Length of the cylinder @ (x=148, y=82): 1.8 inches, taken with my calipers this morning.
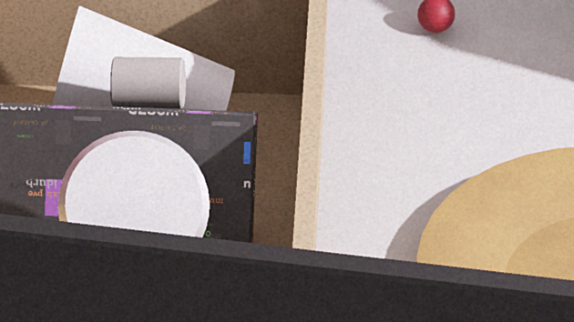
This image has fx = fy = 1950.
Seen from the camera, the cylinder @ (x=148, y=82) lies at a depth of 46.7 inches.
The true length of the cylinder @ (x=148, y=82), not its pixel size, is 1.8 inches.
